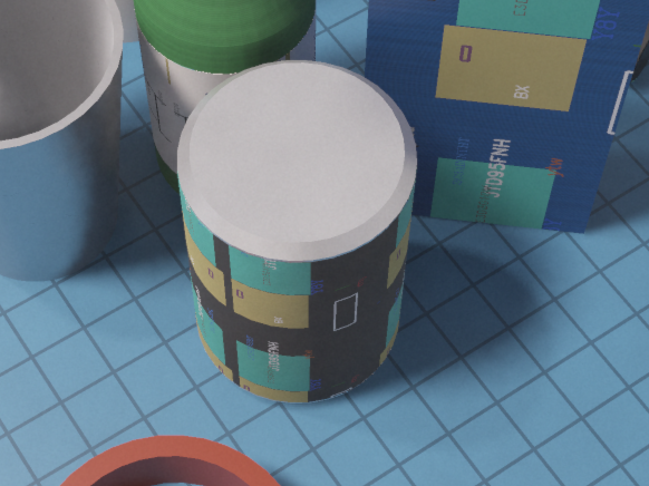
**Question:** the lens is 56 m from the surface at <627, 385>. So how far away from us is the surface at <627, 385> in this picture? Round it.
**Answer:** I think there's been a mix-up: it looks like 56cm, not 56 m.

